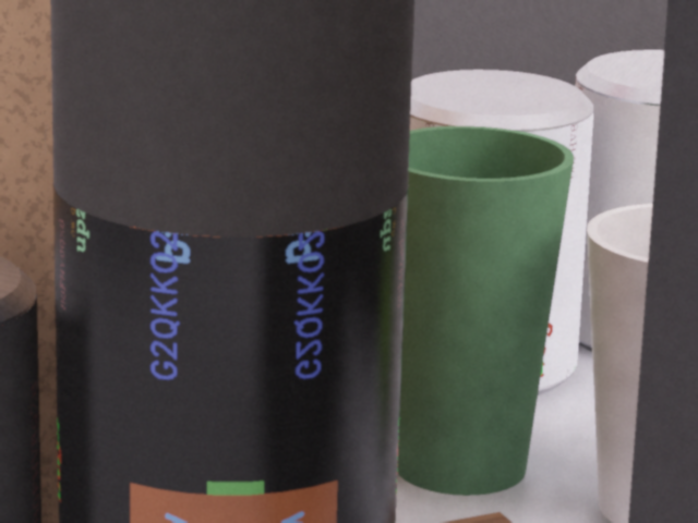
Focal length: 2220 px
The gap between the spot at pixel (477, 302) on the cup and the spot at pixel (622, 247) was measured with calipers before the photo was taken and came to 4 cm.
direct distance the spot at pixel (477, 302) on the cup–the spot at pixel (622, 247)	4 cm
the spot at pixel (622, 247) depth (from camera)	54 cm
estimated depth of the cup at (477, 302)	52 cm
